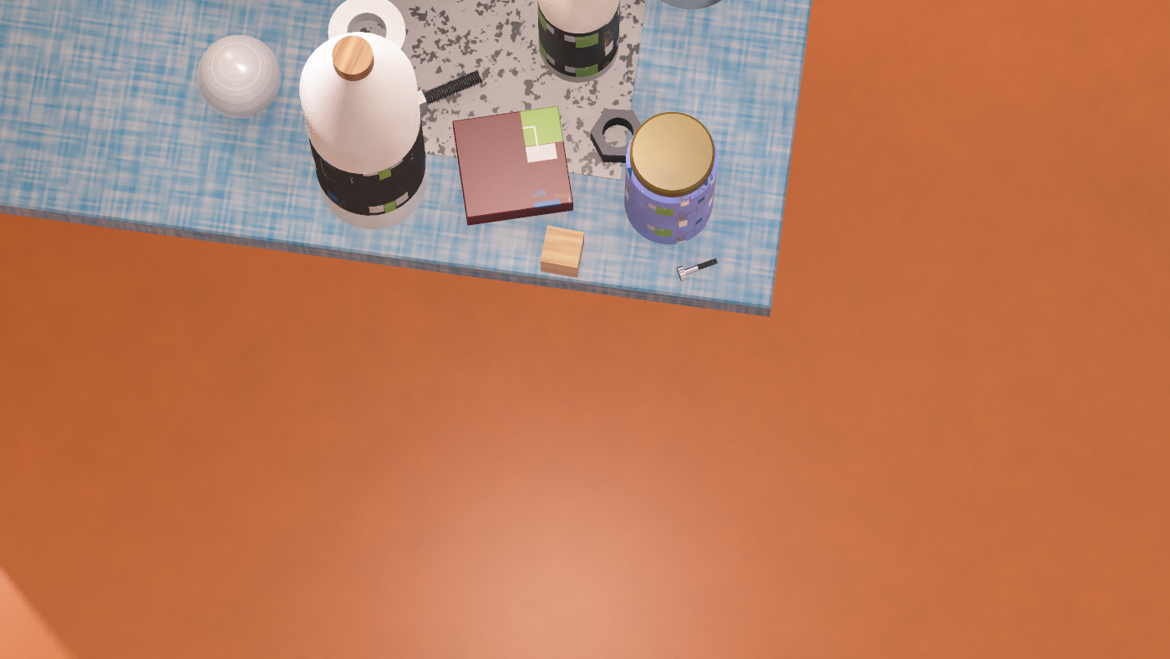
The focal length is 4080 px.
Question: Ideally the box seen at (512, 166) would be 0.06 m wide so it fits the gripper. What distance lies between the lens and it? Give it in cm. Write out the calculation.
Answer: Real span ~ 8.5 cm
Endpoints: (460, 173), (566, 158)
Span in pixels = sqrt((566 - 460)**2 + (173 - 158)**2) = 107 px
Depth = focal length * real span / span in pixels = 4080 * 8.5 / 107 = 324.1 cm
